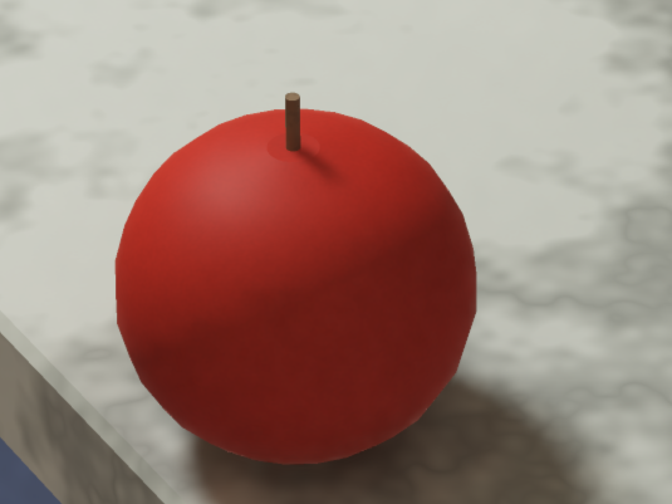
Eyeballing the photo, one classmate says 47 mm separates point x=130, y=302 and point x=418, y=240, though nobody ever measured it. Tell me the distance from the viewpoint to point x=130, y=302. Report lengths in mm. about 722 mm
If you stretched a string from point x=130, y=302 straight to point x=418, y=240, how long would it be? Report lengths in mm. about 50 mm
